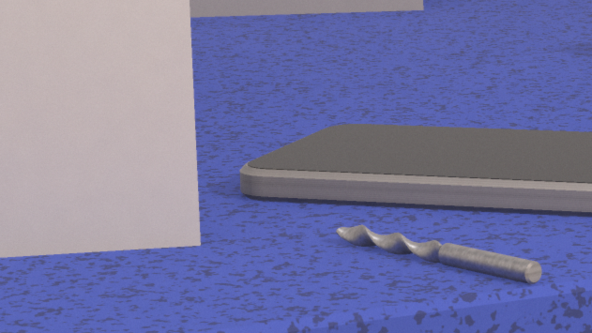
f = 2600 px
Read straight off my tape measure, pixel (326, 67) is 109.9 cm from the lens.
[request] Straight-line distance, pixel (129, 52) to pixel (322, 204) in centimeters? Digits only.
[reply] 9.7
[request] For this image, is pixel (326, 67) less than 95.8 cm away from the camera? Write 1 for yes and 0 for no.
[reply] 0
